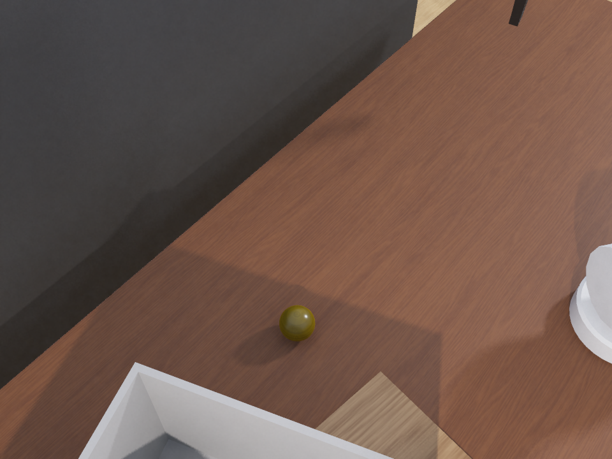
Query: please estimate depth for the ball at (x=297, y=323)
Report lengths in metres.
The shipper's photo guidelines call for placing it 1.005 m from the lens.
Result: 0.768 m
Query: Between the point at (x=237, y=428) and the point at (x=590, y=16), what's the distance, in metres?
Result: 0.996 m
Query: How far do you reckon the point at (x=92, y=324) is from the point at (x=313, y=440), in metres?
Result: 0.373 m
